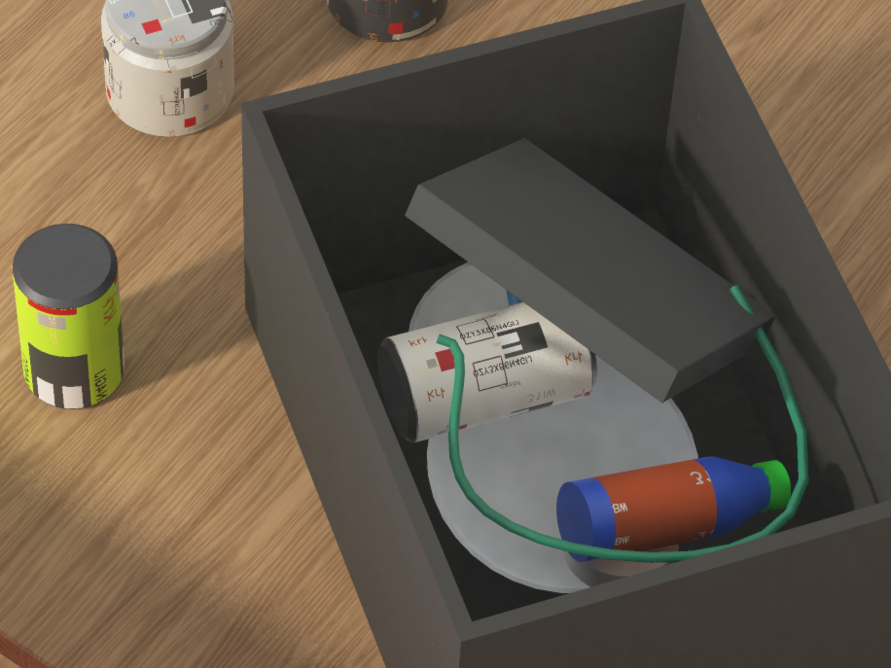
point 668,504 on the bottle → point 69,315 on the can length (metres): 0.4
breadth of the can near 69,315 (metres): 0.06
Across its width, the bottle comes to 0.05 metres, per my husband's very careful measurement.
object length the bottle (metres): 0.15
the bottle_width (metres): 0.05
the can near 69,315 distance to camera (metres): 2.33
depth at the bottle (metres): 2.22
